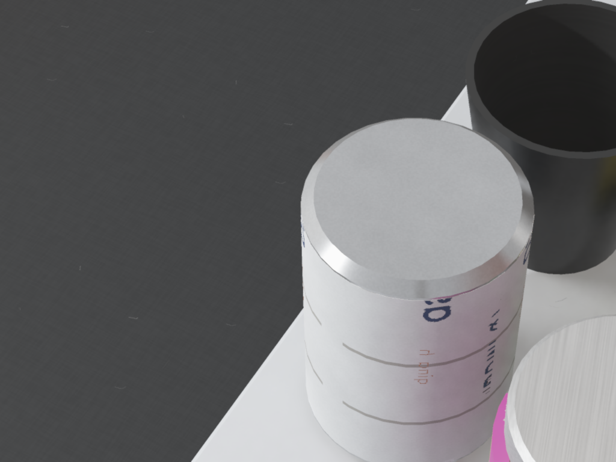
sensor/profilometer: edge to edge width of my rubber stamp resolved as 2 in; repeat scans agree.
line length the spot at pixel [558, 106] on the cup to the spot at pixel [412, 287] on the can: 6.8 in
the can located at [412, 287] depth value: 21 in
